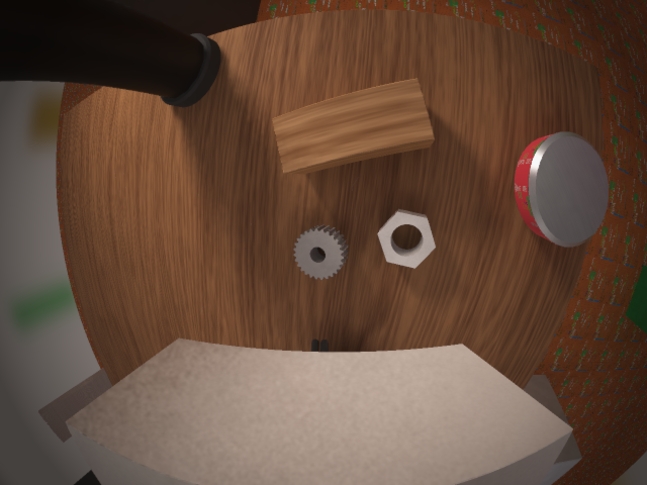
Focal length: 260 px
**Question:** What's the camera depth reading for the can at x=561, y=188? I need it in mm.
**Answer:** 120 mm.

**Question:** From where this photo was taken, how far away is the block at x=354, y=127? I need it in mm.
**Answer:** 154 mm.

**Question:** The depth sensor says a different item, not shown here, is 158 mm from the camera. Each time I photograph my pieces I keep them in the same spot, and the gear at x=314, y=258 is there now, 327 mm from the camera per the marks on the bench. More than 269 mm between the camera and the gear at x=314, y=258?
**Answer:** Yes.

